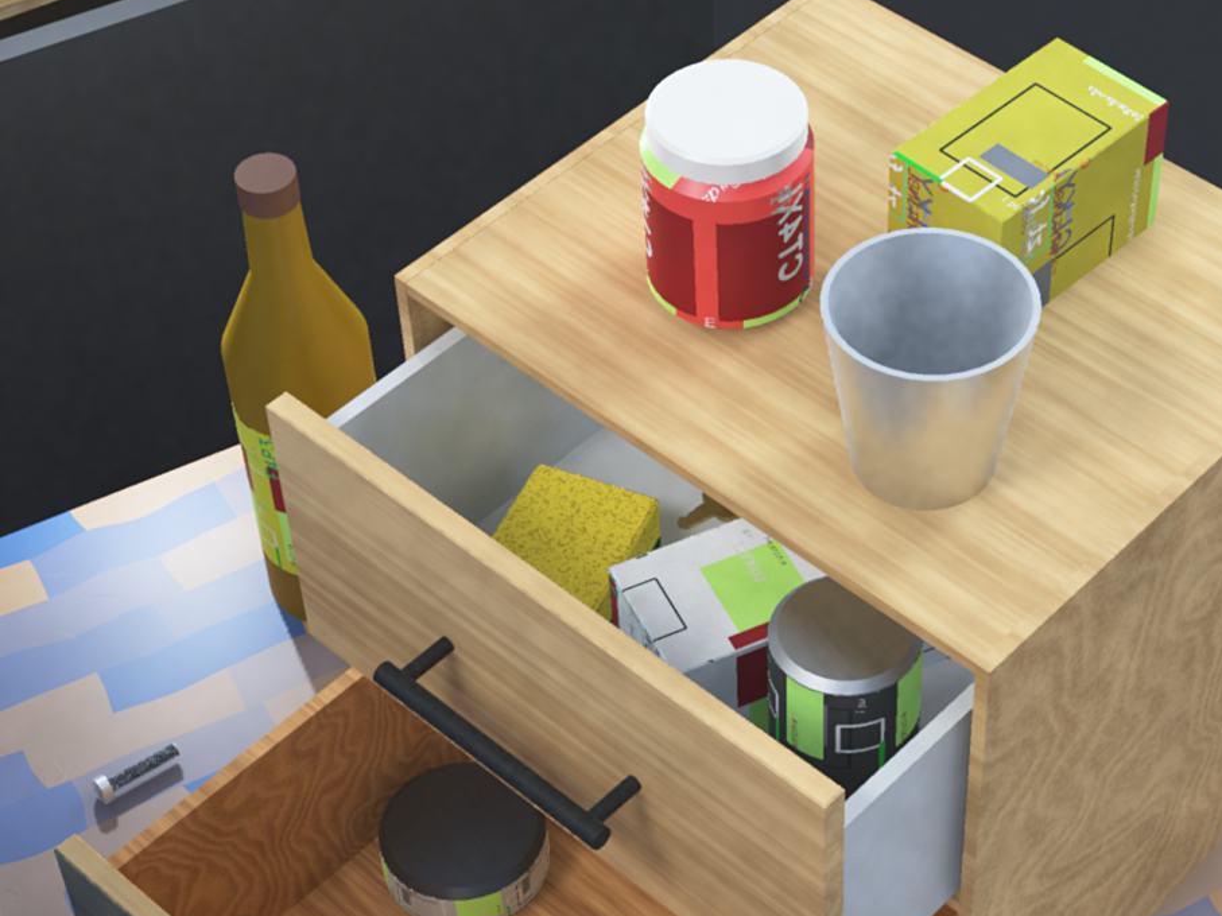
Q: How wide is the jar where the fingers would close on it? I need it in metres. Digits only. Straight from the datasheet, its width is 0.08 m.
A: 0.08
